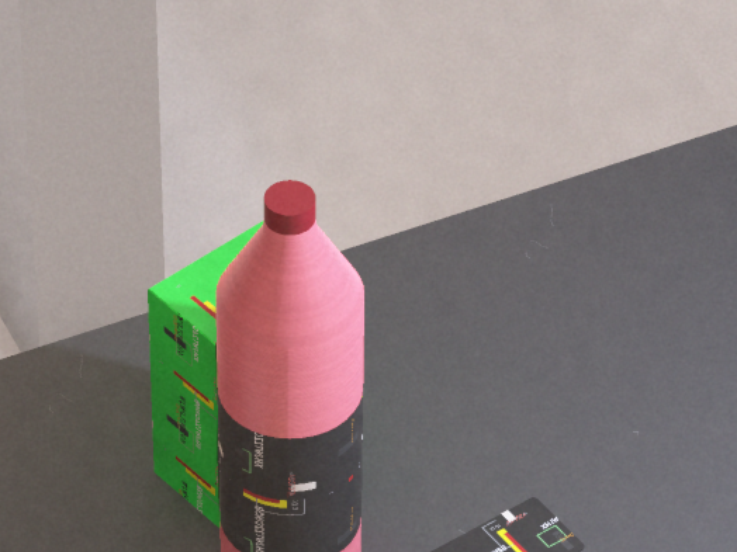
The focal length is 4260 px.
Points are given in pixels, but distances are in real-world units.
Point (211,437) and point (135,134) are 1.3 metres apart.
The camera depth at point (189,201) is 4.3 metres.
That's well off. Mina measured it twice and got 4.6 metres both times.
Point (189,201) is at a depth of 4.6 metres.
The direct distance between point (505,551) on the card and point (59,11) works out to 1.3 metres.
